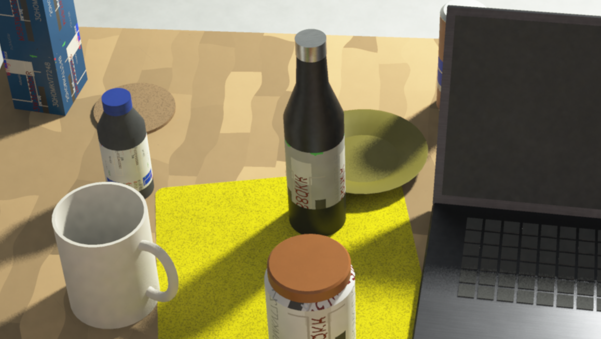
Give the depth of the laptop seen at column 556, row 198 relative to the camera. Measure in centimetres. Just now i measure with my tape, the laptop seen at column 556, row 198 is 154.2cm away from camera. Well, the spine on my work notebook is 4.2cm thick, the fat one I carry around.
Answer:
154.2
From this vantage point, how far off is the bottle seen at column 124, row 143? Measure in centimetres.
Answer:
154.7
